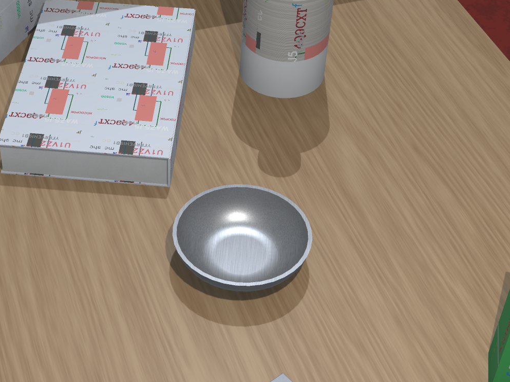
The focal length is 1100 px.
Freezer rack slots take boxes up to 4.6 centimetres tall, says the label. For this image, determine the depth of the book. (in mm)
917
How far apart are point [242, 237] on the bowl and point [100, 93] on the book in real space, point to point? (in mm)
180
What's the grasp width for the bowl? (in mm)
102
